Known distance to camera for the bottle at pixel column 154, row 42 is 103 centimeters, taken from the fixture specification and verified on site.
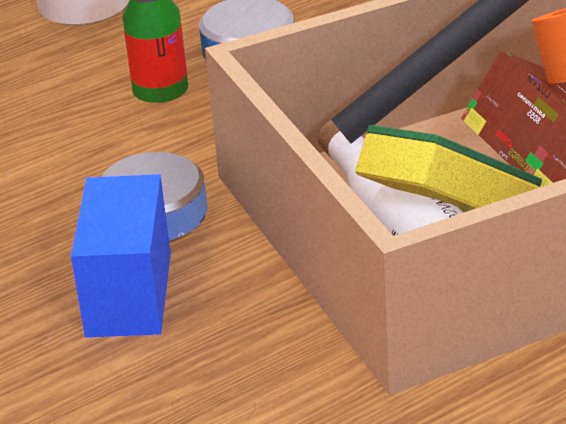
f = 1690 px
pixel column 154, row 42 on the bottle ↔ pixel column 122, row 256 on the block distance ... 23 centimeters
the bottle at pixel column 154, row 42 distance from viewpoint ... 103 centimeters
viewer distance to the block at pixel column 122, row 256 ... 84 centimeters
